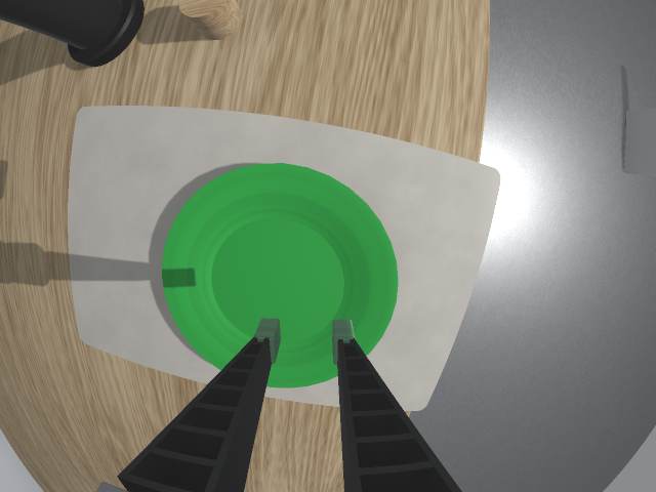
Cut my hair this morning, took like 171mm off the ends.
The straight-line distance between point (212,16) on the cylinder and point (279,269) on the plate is 209mm.
